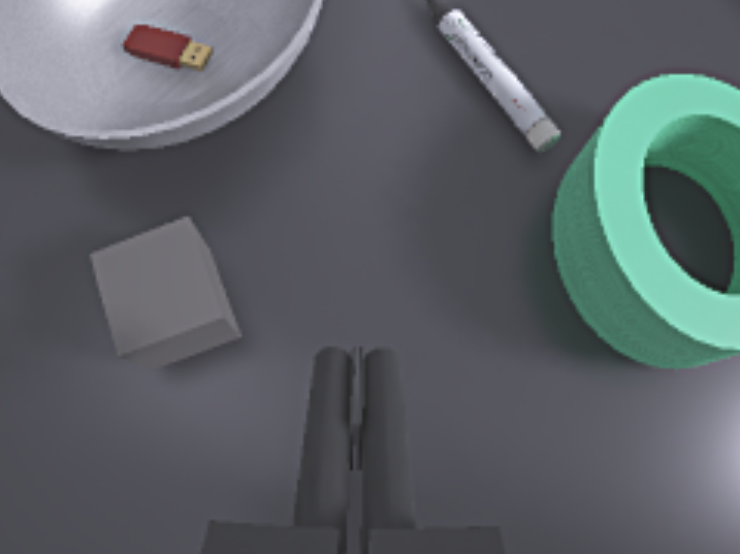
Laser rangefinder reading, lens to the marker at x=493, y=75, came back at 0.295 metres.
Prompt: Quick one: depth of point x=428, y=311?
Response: 0.275 metres

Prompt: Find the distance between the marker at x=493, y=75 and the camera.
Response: 0.295 metres

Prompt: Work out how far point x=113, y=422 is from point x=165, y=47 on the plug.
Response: 0.195 metres

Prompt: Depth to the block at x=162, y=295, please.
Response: 0.225 metres

